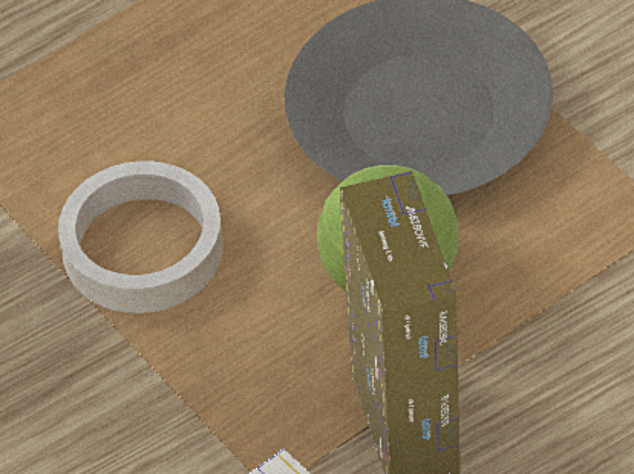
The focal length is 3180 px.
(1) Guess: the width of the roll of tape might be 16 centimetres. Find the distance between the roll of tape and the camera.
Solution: 190 centimetres
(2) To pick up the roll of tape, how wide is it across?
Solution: 9 centimetres
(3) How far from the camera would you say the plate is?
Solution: 194 centimetres
